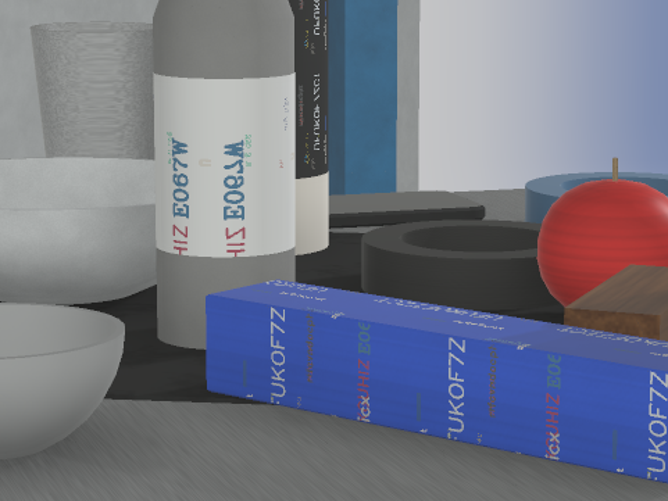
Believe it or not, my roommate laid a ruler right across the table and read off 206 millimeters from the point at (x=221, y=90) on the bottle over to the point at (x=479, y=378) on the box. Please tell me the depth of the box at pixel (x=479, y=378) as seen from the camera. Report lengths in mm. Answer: 824
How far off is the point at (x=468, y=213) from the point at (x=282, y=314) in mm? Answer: 462
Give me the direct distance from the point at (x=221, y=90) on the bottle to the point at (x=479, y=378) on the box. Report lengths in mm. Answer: 206
